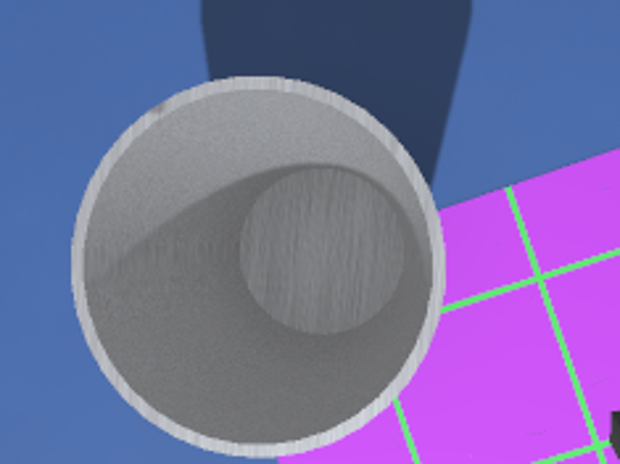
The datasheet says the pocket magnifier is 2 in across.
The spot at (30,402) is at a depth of 14 in.
